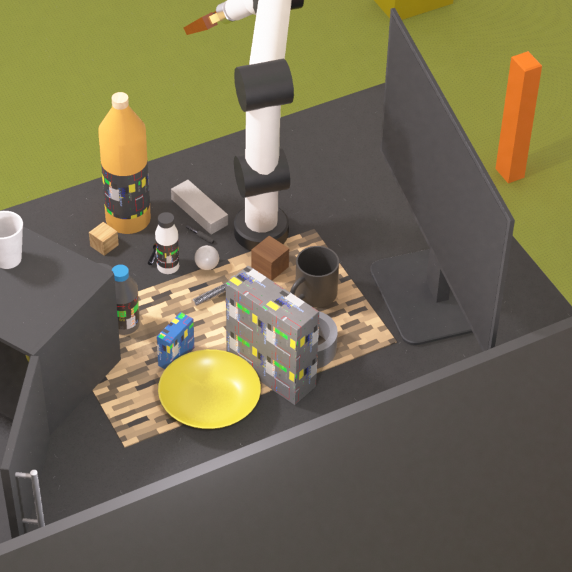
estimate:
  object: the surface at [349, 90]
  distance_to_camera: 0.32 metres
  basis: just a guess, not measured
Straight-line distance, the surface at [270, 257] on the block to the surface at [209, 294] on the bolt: 0.13 metres.
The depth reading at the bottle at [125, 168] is 3.32 metres.
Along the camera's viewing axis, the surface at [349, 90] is 5.08 metres out.
